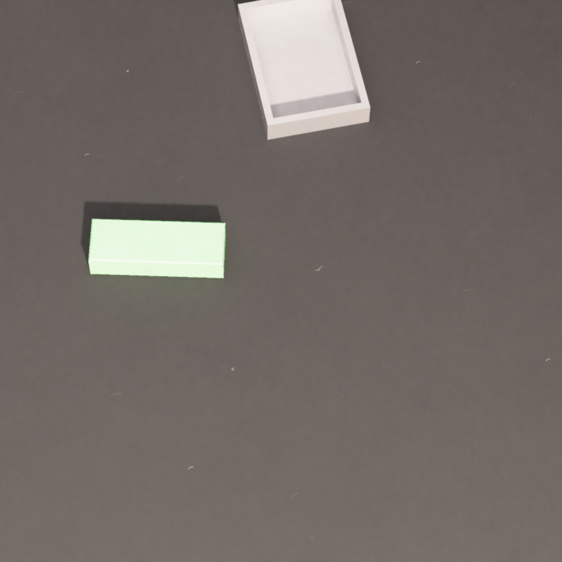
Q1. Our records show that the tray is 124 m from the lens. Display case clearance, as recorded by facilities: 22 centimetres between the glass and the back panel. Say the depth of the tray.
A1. About 124 centimetres, going by the photo. Is 124 m a typo?

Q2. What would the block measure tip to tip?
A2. 8 centimetres

